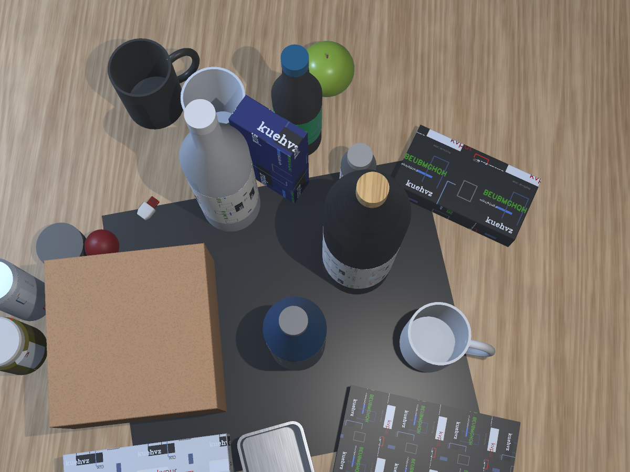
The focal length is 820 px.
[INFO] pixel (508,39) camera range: 1129 millimeters
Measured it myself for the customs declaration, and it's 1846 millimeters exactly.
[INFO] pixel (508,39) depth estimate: 1846 millimeters
